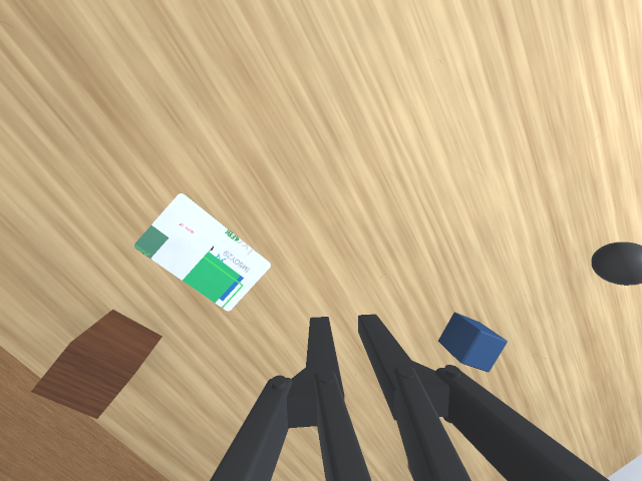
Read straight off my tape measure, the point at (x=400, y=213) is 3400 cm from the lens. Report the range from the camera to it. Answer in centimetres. 3400 cm can't be right. It looks like about 21.4 cm.
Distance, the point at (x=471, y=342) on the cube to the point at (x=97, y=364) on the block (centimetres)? 28 cm
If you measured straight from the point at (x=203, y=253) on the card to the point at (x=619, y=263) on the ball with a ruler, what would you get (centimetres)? 37.4 cm
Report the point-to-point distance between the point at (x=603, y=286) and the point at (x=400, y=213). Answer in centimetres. 26.5 cm
